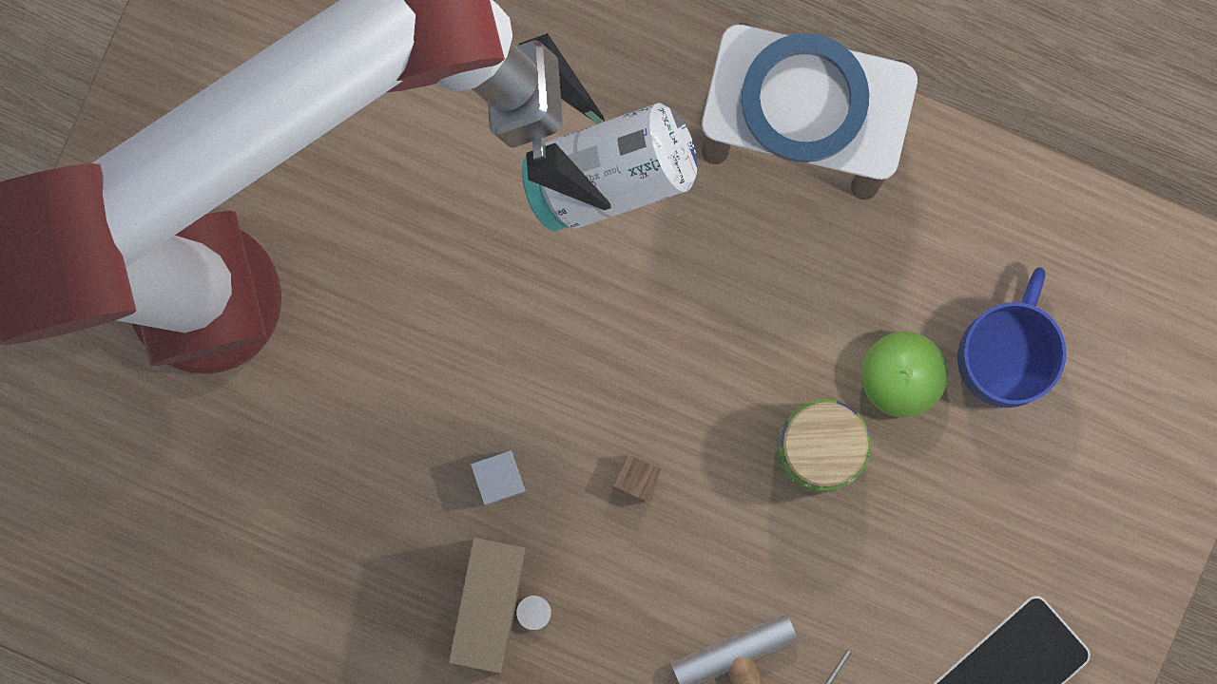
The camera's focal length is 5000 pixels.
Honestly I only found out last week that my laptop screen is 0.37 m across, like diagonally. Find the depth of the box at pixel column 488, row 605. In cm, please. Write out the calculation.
Physical size ~ 4.6 cm
Endpoints: (461, 600), (513, 610)
Size in the image = sqrt((513 - 461)**2 + (610 - 600)**2) = 53 px
Depth = focal length * physical size / size in the image = 5000 * 4.6 / 53 = 434.0 cm
